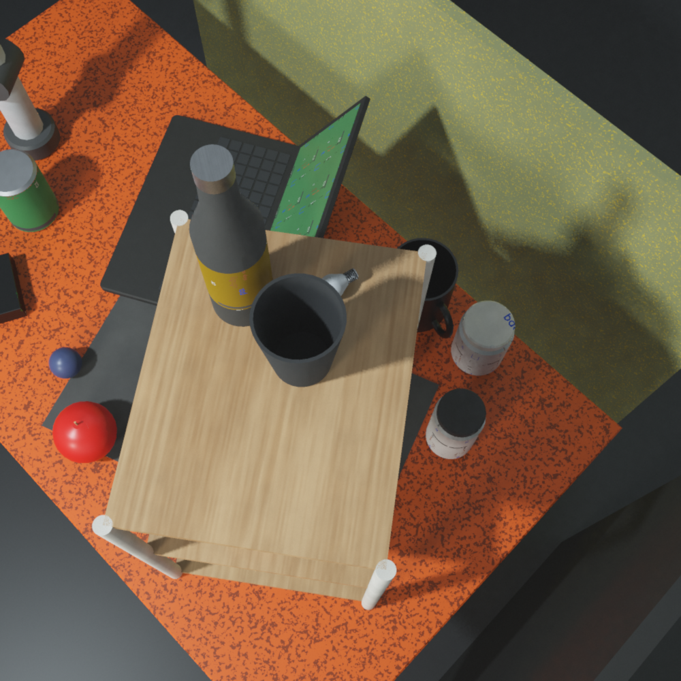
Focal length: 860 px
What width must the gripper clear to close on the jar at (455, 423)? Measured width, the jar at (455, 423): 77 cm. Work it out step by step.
77 cm can't be right, so I'll go by the picture.
Distance from the camera ≈ 103.9 cm
Edges: (433, 410), (477, 436)
Apparent size = sqrt((477 - 433)^2 + (436 - 410)^2) = 51 px
True size = distance from the camera * apparent size / focal length = 103.9 * 51 / 860 = 6.2 cm
